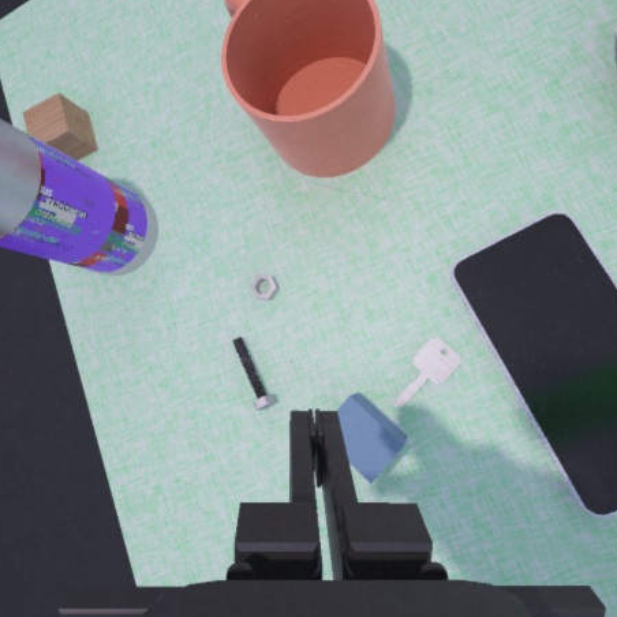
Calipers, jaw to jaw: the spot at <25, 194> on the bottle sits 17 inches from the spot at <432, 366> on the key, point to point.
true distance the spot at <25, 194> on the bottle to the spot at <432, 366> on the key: 17 inches
